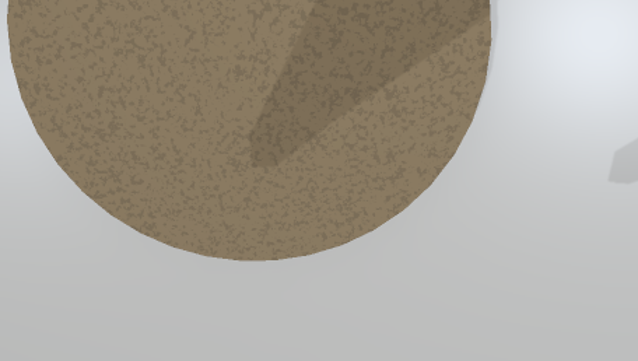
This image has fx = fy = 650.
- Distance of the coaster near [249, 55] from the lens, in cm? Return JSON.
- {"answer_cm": 13.5}
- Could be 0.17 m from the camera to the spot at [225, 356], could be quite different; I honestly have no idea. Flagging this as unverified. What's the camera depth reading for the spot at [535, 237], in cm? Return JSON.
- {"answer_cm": 16.4}
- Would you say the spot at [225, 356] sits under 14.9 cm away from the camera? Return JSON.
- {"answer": false}
